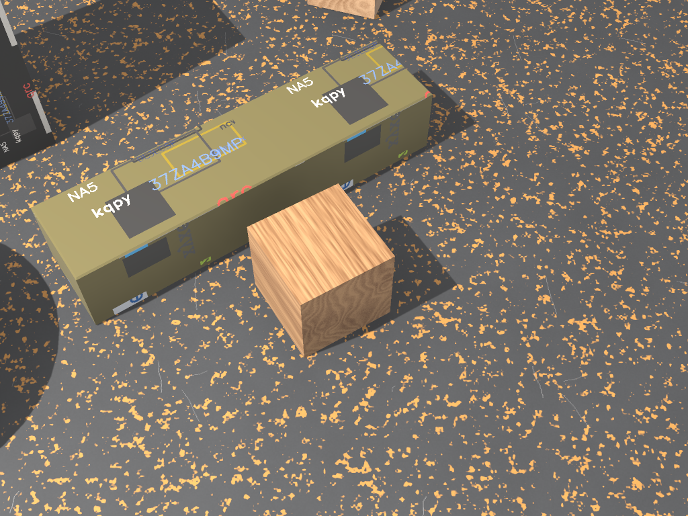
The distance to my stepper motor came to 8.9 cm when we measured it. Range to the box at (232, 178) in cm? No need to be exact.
Maybe 40 cm.

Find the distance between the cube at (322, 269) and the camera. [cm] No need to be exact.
37 cm from the camera.

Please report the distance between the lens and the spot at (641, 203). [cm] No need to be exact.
That's 45 cm.

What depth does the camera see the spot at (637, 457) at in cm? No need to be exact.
It's roughly 37 cm from the lens.

